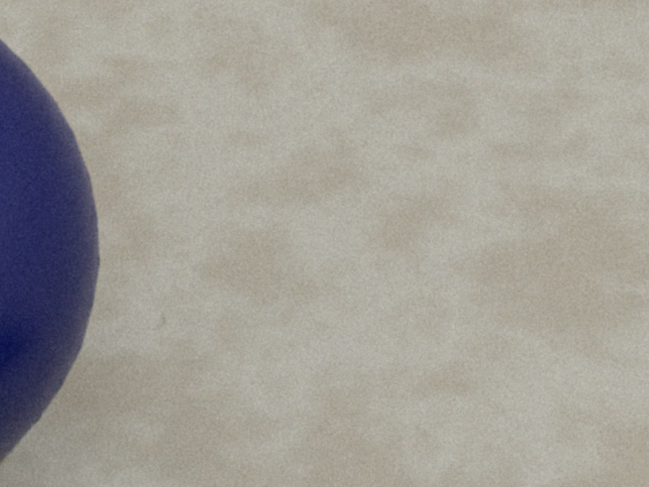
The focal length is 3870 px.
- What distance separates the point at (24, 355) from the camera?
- Around 45.9 cm.
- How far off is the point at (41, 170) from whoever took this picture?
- Around 45.9 cm.
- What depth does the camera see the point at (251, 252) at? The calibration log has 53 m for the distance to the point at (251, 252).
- It looks closer to 52.7 cm, so I'd double-check that 53 m.
